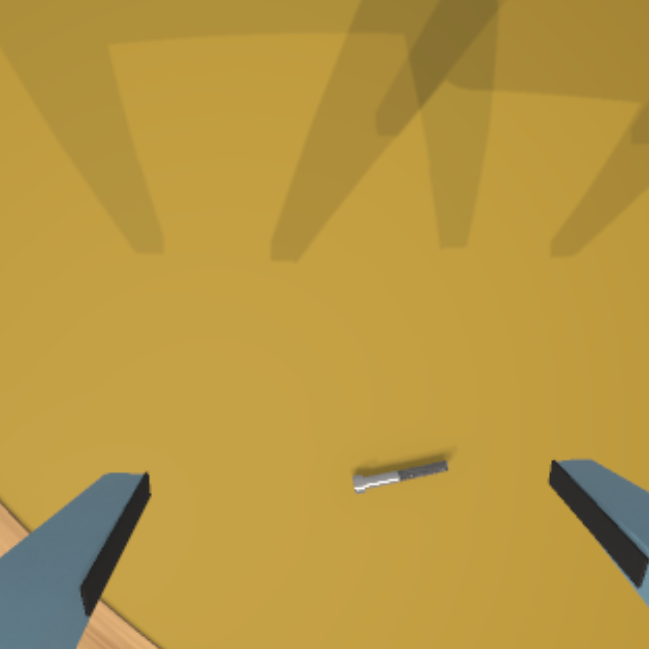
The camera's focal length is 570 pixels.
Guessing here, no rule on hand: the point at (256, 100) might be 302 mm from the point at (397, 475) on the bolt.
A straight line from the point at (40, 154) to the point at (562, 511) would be 218 mm long.
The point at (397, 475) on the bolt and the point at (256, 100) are 125 mm apart.
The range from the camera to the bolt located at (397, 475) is 179 mm.
